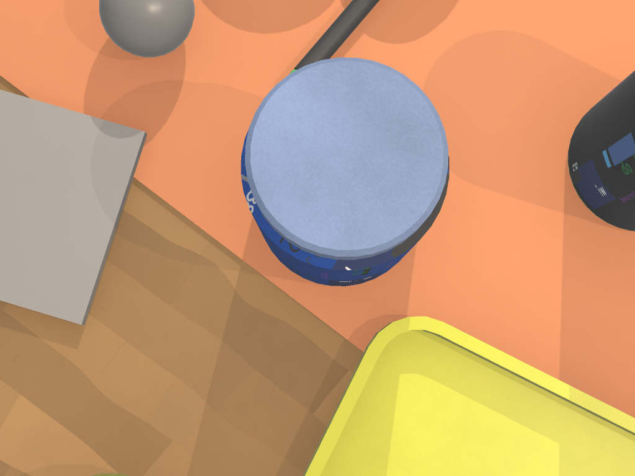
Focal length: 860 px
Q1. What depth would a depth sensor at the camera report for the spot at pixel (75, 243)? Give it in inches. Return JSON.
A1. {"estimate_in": 15.5}

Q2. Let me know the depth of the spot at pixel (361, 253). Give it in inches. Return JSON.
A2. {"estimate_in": 11.4}

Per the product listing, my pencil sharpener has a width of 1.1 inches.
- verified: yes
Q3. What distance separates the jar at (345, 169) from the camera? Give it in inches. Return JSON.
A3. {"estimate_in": 11.5}

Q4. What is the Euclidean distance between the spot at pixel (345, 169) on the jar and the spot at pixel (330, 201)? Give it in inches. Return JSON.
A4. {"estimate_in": 0.5}

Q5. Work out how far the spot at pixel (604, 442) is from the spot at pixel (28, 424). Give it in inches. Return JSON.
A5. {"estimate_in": 10.3}

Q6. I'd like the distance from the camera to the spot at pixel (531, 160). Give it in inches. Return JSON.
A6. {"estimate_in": 15.9}

